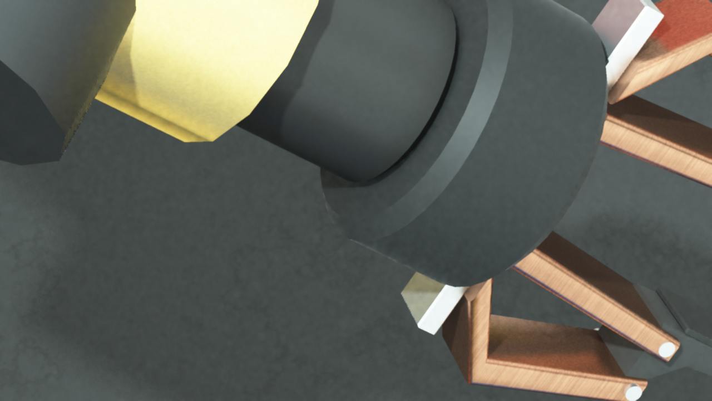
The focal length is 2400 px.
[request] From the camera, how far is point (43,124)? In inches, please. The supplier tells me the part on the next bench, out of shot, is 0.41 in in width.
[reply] Roughly 20.2 in from the viewpoint.
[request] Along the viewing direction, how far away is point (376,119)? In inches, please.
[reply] 22.1 in from the camera.
